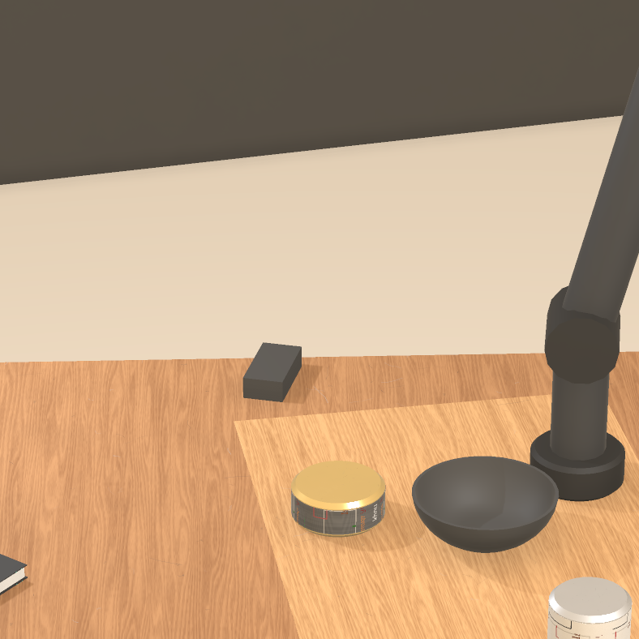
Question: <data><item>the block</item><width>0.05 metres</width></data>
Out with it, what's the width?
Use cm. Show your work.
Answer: Physical span ~ 5.0 cm, as given
No estimate is needed, so the answer is 5.0 cm.
